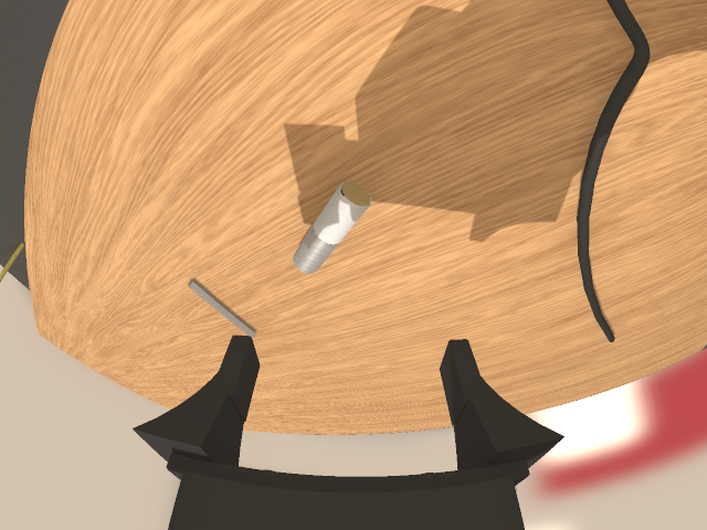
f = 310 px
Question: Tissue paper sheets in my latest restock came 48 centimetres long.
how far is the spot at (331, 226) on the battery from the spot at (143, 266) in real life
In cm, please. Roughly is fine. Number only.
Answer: 16

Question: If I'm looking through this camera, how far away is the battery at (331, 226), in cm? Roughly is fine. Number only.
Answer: 12

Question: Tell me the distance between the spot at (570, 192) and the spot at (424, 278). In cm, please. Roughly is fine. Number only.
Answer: 9

